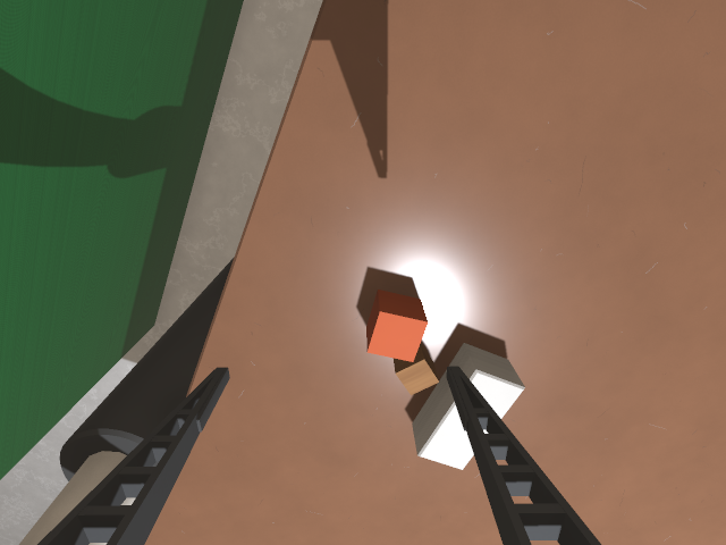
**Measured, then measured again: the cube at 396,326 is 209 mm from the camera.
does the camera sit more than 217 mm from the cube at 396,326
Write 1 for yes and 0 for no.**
0

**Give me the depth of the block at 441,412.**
239 mm from the camera.

